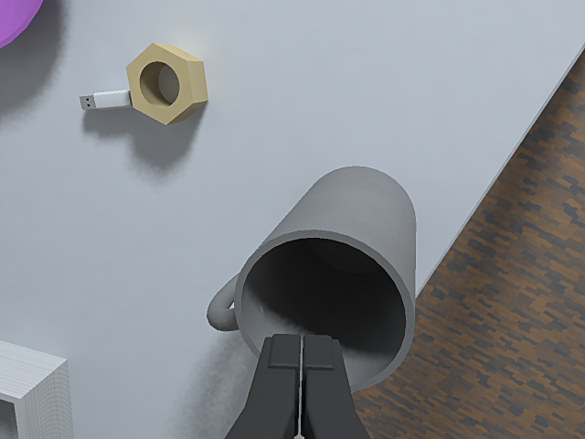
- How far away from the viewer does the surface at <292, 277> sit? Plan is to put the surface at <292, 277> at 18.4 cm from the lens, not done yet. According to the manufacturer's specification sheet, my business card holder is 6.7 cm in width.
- around 23.8 cm
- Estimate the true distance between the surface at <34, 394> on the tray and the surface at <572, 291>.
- around 108.5 cm
